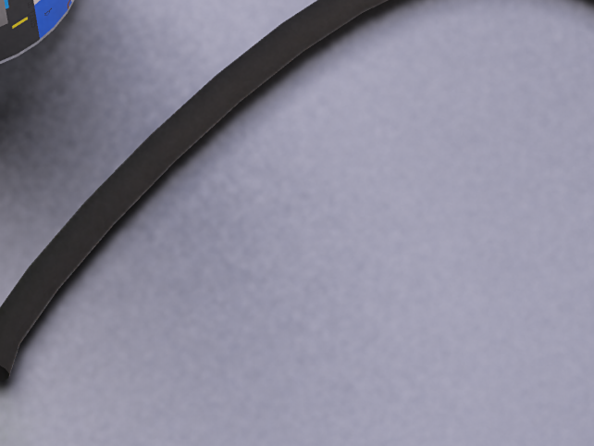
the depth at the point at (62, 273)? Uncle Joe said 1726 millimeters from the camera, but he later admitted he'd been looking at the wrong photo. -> 654 millimeters.
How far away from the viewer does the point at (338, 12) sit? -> 682 millimeters.
